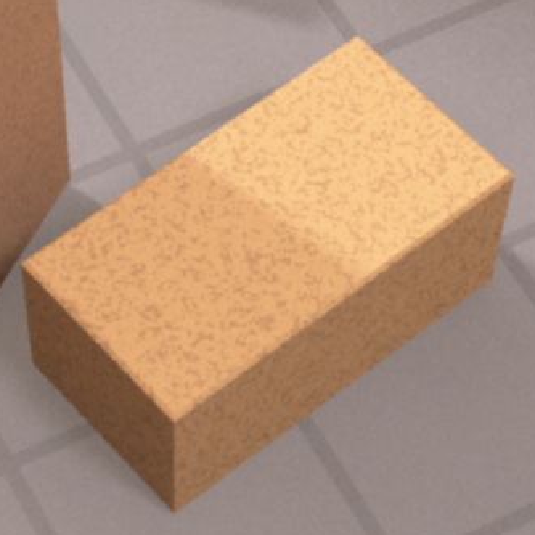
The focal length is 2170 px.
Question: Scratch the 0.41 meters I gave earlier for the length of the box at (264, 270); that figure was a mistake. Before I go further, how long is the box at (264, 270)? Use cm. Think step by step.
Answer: Distance: about 39.4 cm
Edges: (74, 405), (455, 124)
Size in the image = sqrt((455 - 74)^2 + (405 - 124)^2) = 473 px
True size = distance * size in the image / focal length = 39.4 * 473 / 2170 = 8.6 cm
